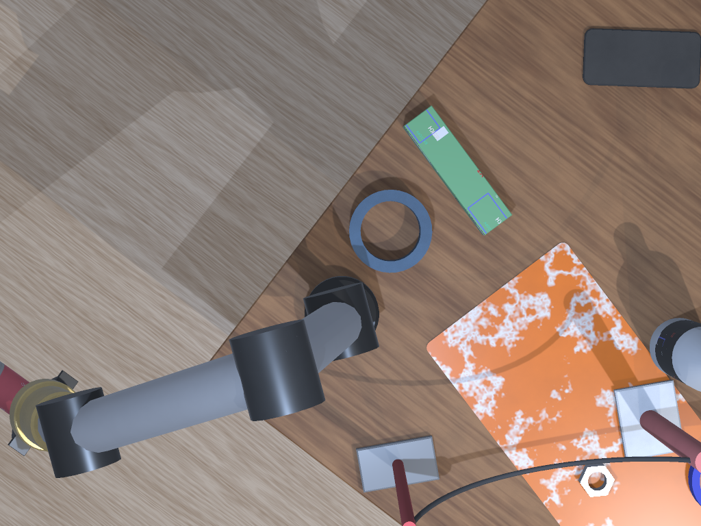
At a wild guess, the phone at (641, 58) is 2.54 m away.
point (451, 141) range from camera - 2.1 m
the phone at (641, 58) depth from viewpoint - 2.13 m
